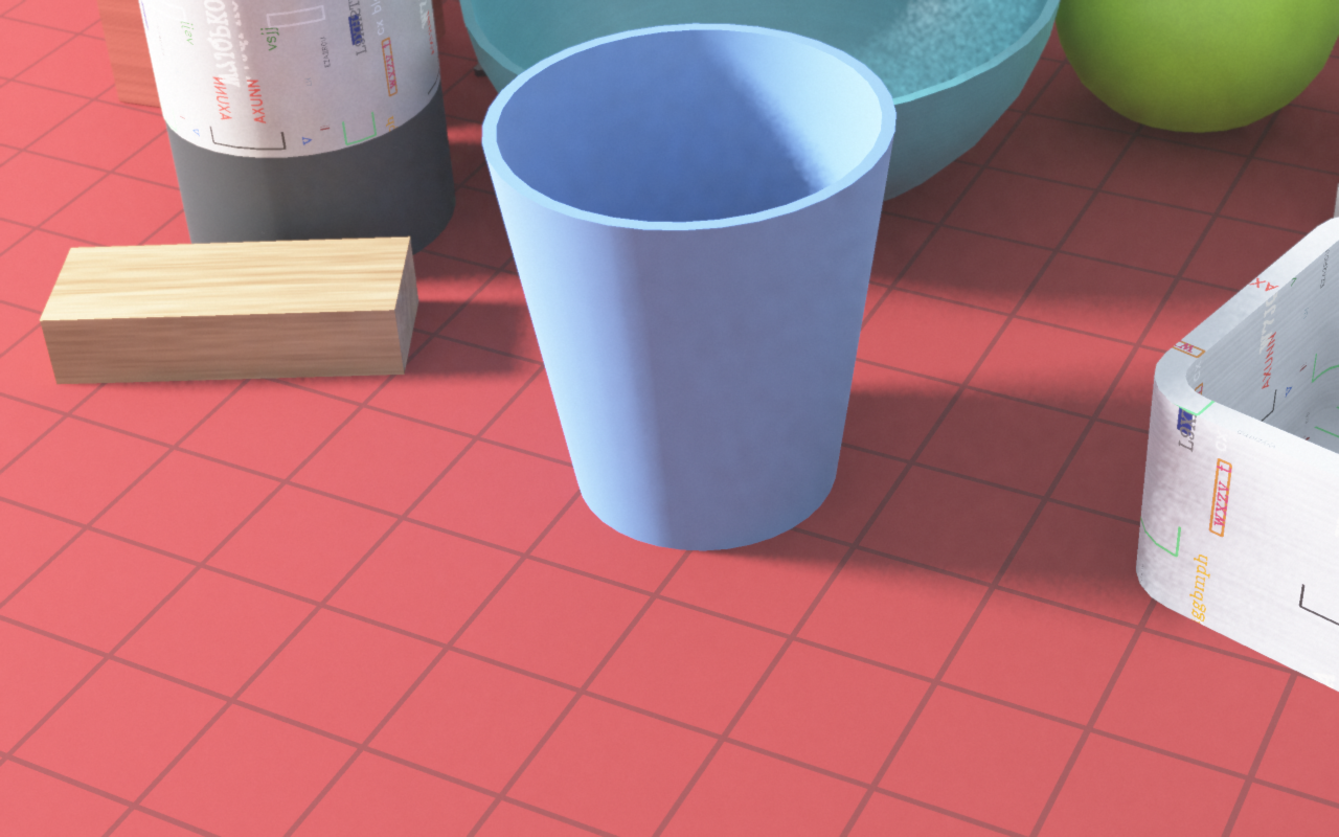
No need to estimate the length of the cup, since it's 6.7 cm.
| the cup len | 6.7 cm. |
